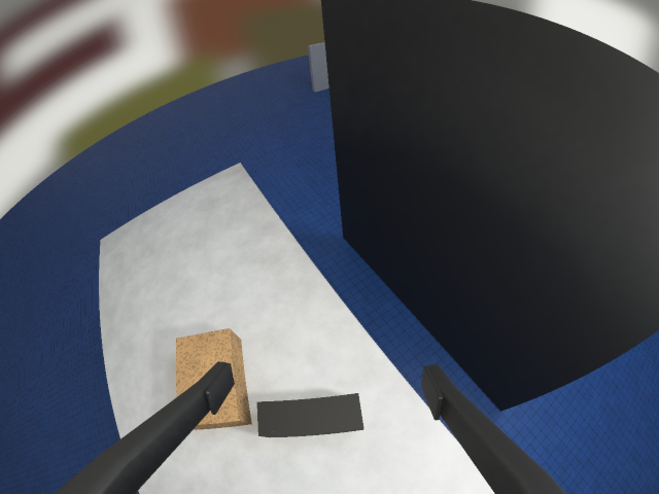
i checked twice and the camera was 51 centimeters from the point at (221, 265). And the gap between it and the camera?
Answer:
51 centimeters
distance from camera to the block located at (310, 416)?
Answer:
30 centimeters
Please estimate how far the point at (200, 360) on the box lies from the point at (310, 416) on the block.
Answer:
17 centimeters
